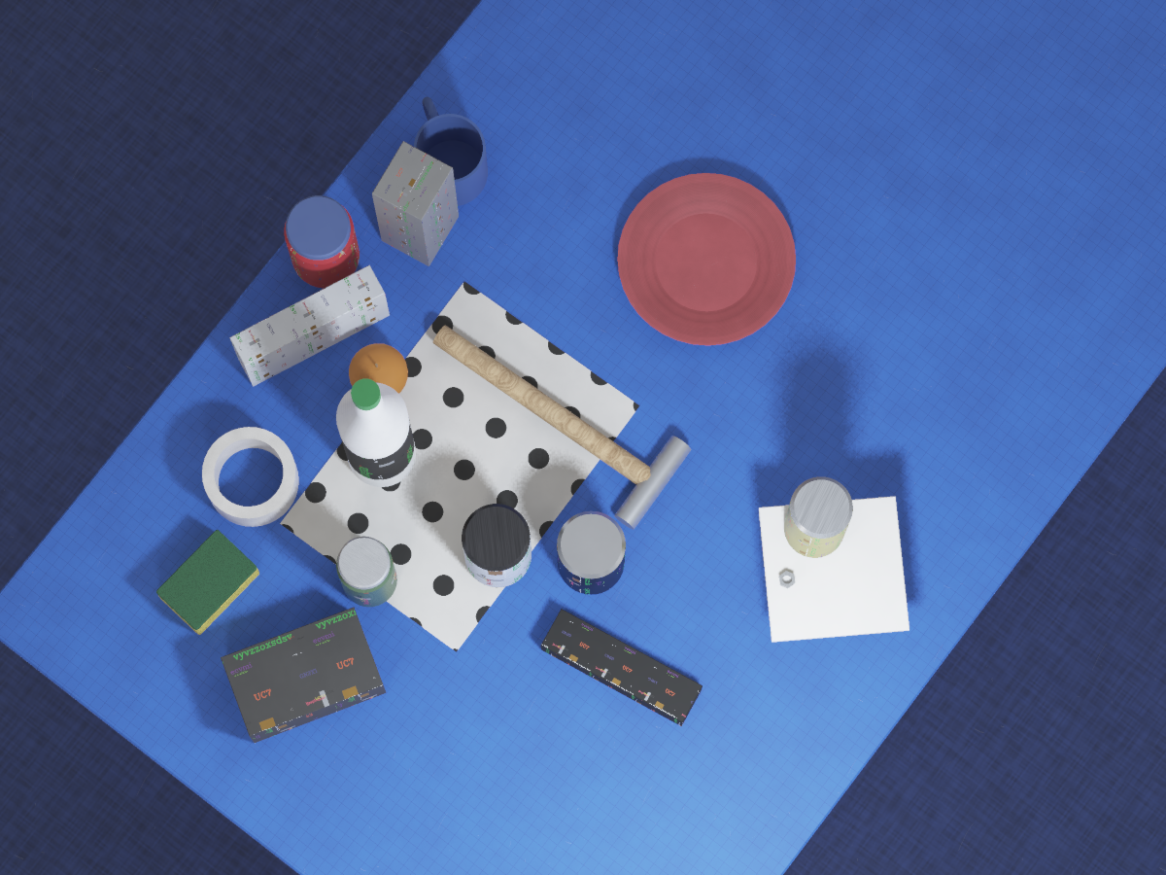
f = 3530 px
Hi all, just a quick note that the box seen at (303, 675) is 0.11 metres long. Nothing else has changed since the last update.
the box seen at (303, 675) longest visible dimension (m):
0.11
